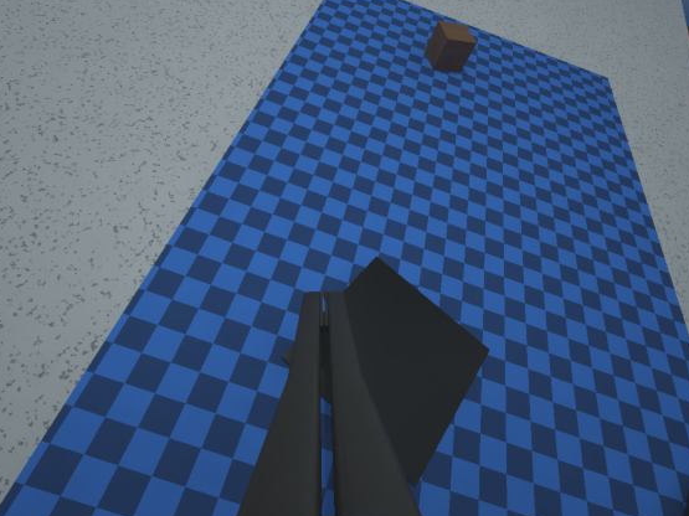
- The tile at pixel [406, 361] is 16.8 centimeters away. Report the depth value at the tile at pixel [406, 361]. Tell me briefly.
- 16.8 centimeters.
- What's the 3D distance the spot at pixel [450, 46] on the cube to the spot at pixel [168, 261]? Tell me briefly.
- 26.8 centimeters
